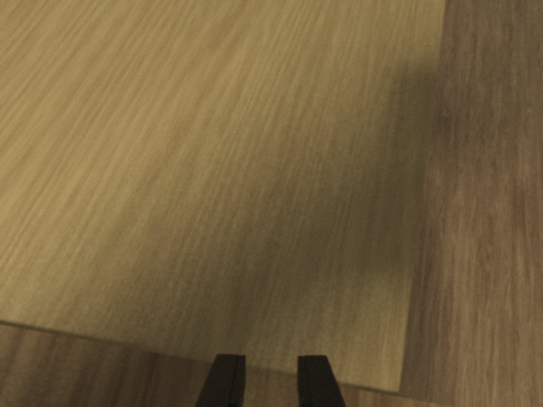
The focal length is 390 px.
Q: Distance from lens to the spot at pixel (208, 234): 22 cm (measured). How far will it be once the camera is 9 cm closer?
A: That would be 13 cm.
